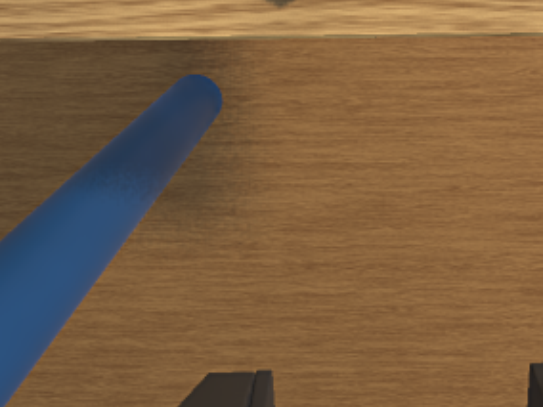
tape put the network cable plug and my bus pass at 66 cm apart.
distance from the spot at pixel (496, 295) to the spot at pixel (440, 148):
31 cm
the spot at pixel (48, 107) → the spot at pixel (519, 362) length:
99 cm
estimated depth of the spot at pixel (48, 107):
138 cm
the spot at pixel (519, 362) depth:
145 cm
